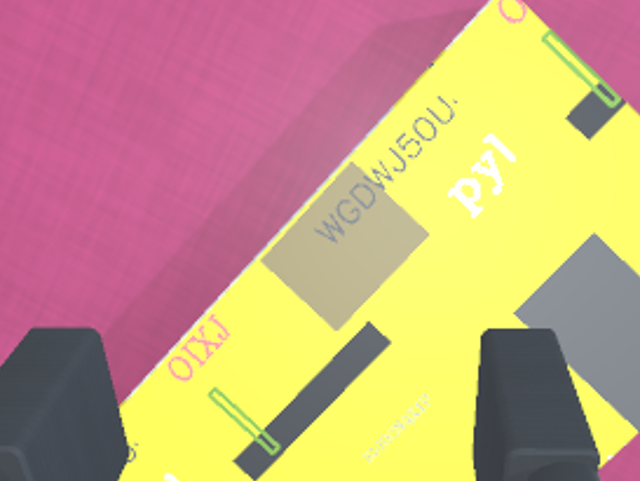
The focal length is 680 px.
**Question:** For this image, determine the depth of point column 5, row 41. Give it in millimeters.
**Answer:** about 234 mm

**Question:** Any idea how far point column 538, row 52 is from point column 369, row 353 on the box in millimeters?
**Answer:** about 99 mm

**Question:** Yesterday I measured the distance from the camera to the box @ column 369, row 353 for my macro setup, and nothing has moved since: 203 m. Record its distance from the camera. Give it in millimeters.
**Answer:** About 203 mm, going by the photo. Is 203 m a typo?

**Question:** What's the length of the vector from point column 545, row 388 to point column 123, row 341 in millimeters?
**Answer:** about 184 mm

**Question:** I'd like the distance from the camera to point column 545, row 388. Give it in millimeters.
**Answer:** about 86 mm

